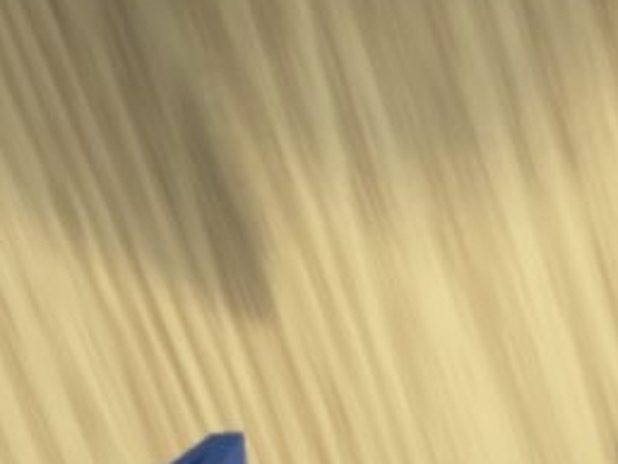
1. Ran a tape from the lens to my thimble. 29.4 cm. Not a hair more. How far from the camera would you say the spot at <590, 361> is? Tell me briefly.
The distance from the camera to the spot at <590, 361> is 14.9 cm.
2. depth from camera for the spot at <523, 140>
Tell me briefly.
The spot at <523, 140> is at a depth of 14.2 cm.
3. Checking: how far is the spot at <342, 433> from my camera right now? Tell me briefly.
The distance from the camera to the spot at <342, 433> is 16.3 cm.
